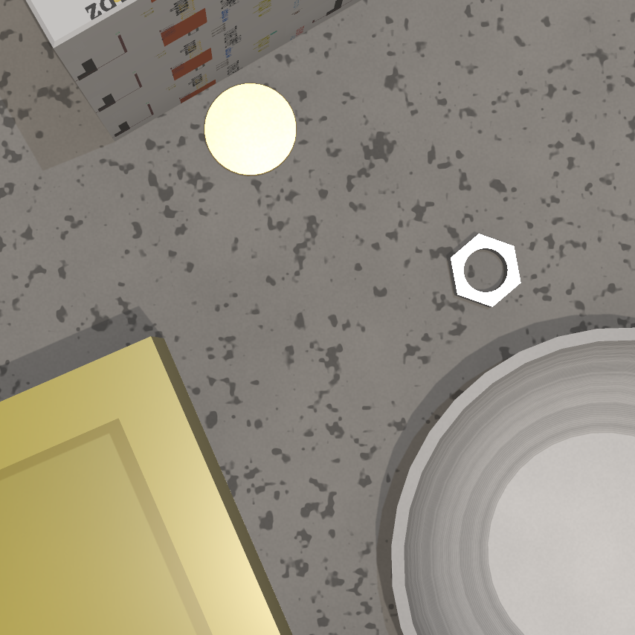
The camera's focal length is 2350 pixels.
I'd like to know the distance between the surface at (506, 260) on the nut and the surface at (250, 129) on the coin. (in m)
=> approx. 0.072m
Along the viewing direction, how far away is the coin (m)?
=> approx. 0.591m
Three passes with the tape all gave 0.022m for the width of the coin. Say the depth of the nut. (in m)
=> approx. 0.555m
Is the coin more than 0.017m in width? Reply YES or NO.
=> YES
